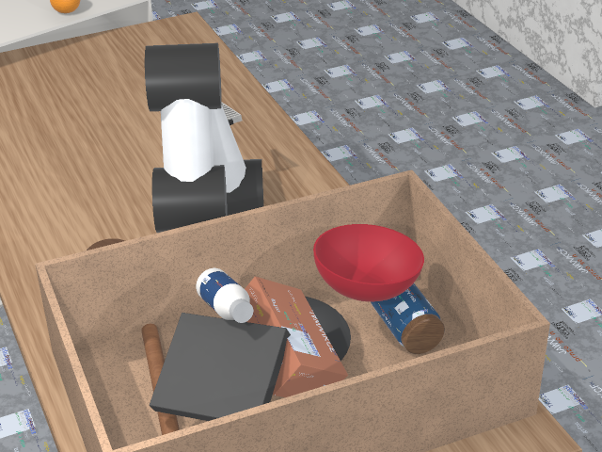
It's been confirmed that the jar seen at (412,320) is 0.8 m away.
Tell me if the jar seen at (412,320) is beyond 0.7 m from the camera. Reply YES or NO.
YES
